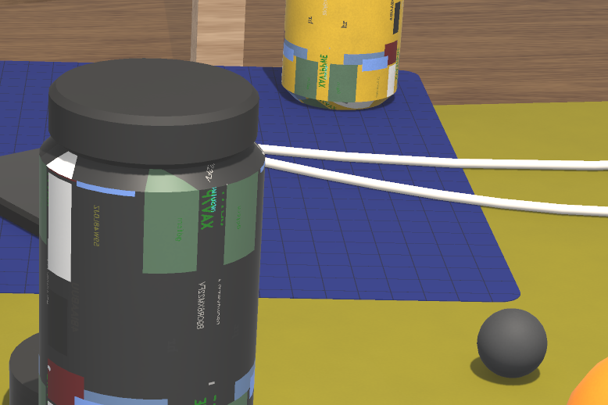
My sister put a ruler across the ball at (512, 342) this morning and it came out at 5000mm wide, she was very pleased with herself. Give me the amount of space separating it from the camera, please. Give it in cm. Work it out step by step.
5000mm can't be right, so I'll go by the picture.
True size ≈ 2.5 cm
Edge pixels: (487, 318), (536, 367)
Apparent size = sqrt((536 - 487)^2 + (367 - 318)^2) = 69 px
Focal length ≈ 1940 px
Distance from the camera = focal length * true size / apparent size = 1940 * 2.5 / 69 = 70.3 cm
